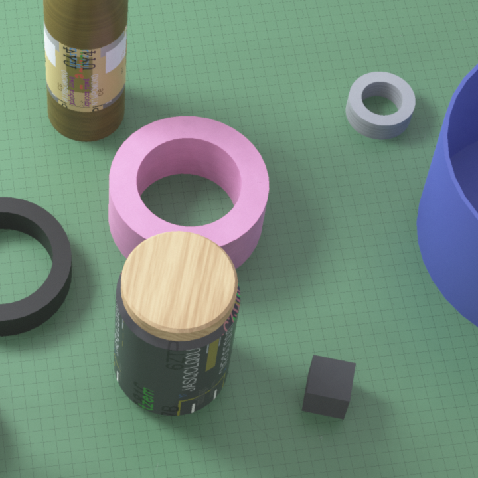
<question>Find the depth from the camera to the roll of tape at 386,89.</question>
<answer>1203 millimetres</answer>
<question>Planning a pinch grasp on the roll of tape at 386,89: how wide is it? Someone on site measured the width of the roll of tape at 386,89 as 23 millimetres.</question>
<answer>23 millimetres</answer>
